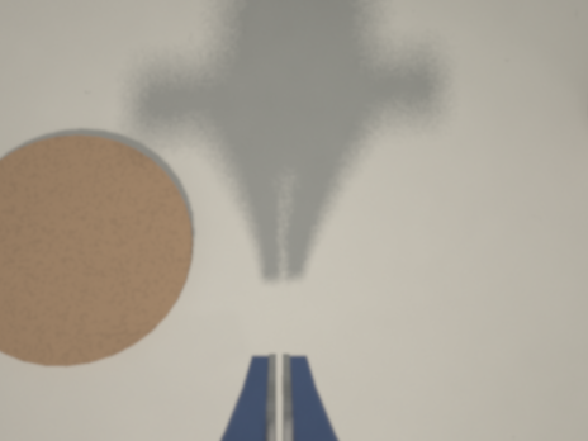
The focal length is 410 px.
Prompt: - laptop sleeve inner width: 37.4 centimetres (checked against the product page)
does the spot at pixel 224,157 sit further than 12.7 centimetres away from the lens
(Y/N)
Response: Y.

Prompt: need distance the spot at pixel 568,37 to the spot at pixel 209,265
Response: Somewhere around 21.9 centimetres.

